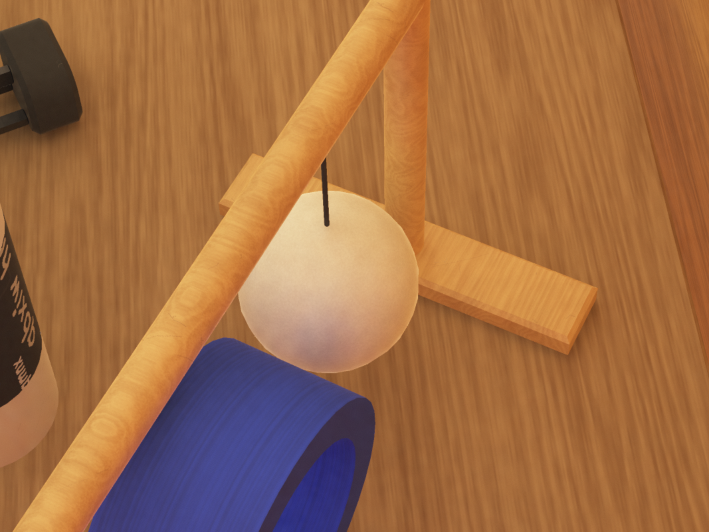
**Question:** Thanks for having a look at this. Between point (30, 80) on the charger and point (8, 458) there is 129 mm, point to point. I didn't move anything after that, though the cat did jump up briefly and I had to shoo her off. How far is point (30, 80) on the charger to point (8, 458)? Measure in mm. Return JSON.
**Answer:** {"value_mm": 129}

